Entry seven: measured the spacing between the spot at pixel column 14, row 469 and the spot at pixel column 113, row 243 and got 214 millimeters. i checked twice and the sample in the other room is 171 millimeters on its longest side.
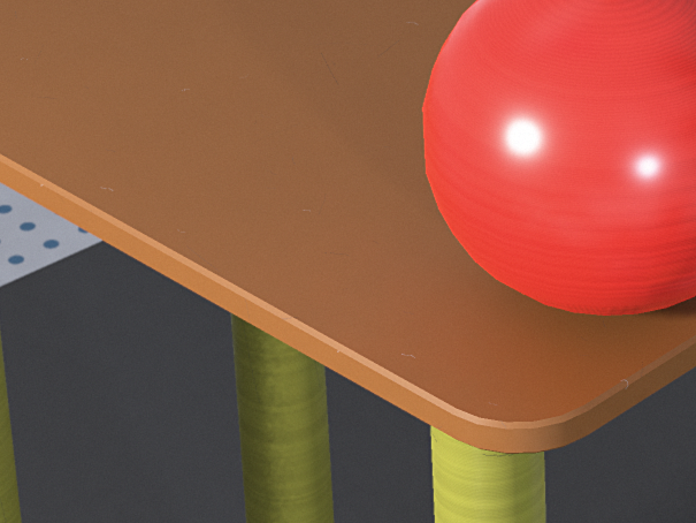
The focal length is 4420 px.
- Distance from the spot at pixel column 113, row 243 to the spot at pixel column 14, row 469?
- 214 millimeters
